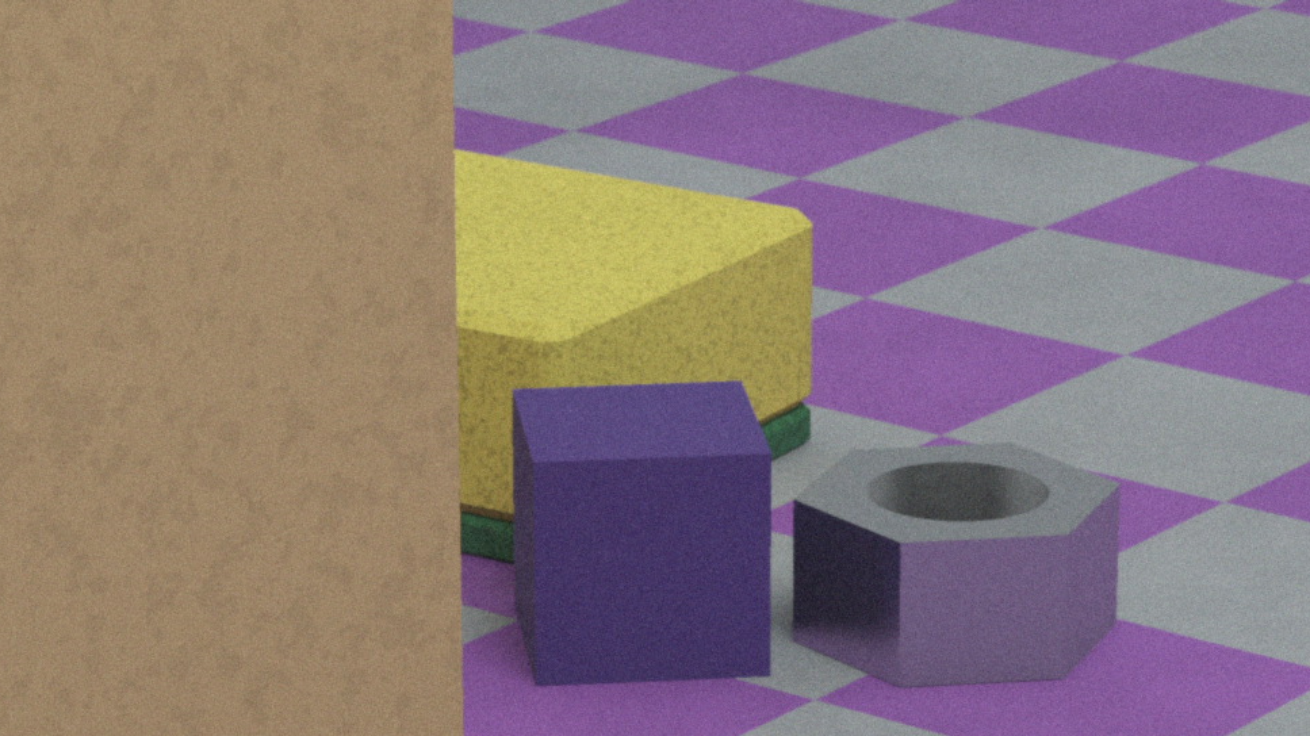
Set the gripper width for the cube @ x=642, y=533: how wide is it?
approximately 0.035 m
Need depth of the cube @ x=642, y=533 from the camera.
approximately 0.751 m
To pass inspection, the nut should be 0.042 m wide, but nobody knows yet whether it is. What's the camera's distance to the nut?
approximately 0.752 m
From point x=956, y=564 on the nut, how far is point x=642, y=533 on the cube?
approximately 0.041 m
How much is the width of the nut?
approximately 0.044 m
